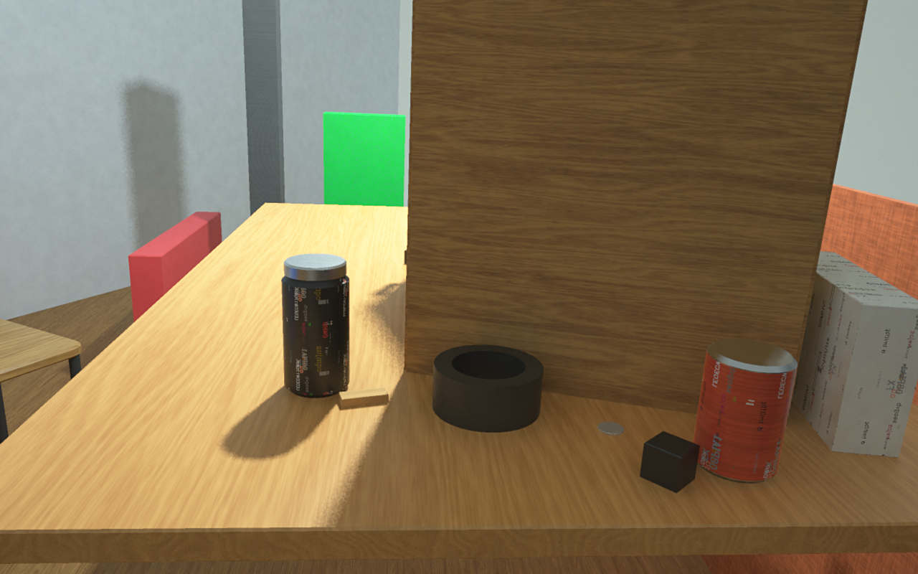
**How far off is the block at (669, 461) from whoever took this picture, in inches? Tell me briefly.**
The depth is 23.5 in.

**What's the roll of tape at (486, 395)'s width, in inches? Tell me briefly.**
Roughly 4.2 in.

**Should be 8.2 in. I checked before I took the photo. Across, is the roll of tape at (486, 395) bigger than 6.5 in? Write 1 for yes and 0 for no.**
1

